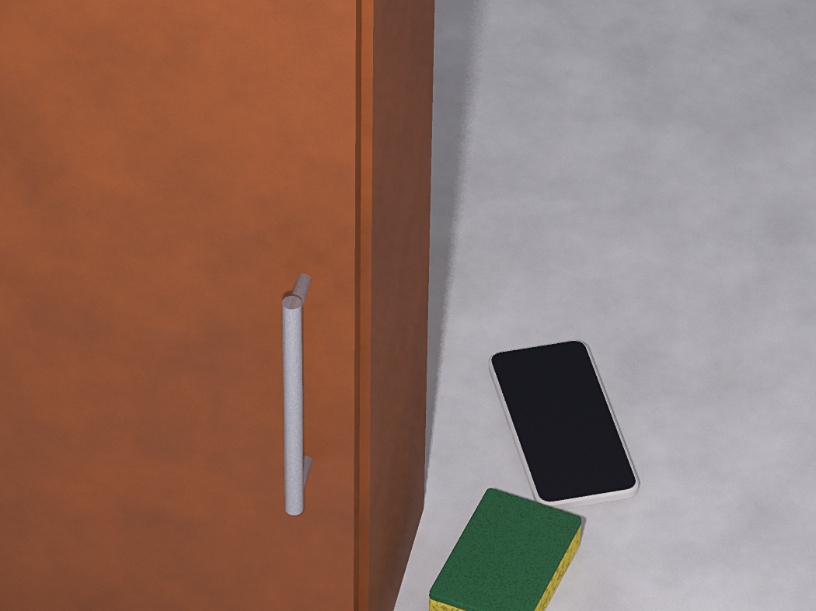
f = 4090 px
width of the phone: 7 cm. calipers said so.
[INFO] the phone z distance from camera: 266 cm
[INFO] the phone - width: 7 cm
